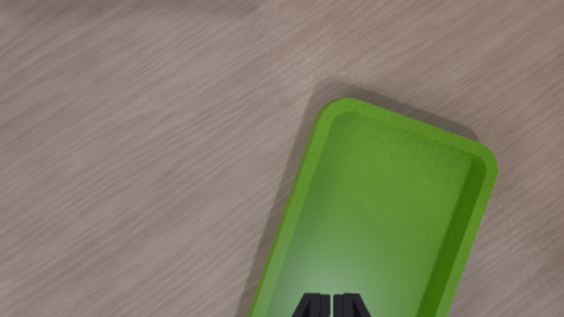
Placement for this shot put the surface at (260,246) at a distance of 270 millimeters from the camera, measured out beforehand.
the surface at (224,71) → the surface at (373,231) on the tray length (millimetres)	131
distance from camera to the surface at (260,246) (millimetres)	270
